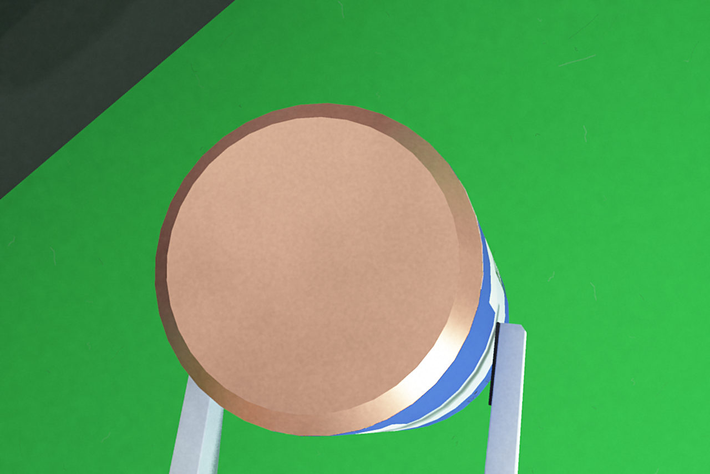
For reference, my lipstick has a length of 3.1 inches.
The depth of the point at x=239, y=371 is 8.2 inches.
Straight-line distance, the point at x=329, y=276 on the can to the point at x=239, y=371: 1 inch.
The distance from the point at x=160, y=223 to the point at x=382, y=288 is 12.4 inches.
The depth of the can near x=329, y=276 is 8.2 inches.
